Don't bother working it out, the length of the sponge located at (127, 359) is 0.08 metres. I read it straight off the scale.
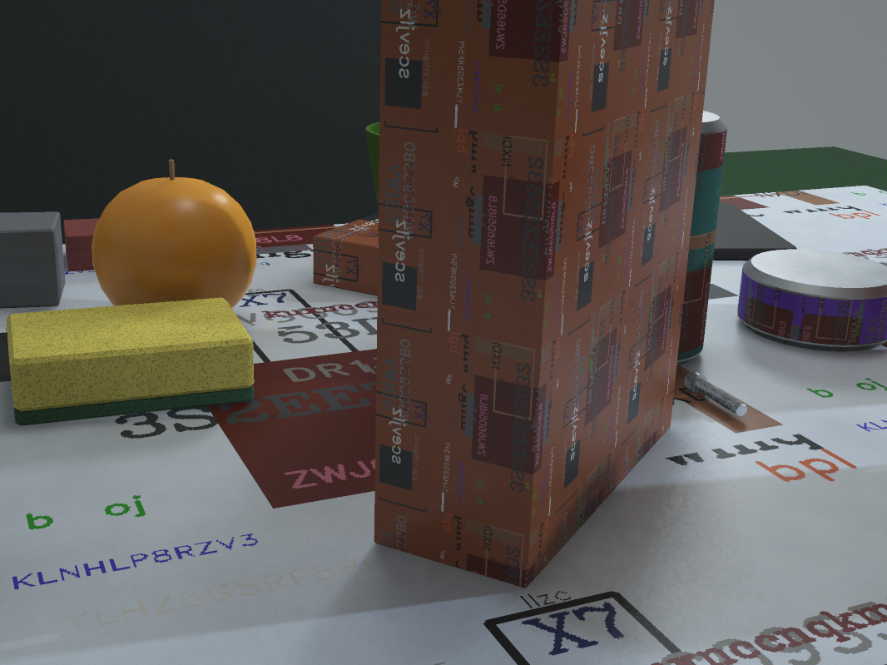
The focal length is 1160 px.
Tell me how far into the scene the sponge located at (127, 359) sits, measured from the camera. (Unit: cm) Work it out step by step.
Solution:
Actual size ≈ 8.0 cm (given)
Opposite edges: (10, 370), (252, 351)
Size in the image = √((252 − 10)² + (370 − 351)²) = 243 px
Depth = focal length × actual size / size in the image = 1160 × 8.0 / 243 = 38.2 cm
